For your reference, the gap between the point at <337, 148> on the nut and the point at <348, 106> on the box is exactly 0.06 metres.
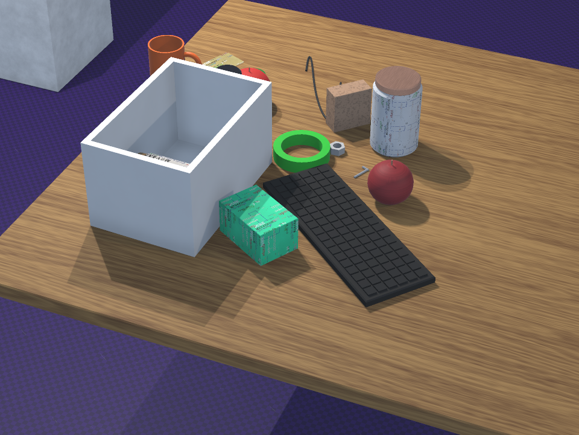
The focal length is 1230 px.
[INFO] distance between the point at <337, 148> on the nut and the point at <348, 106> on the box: 0.06 metres.
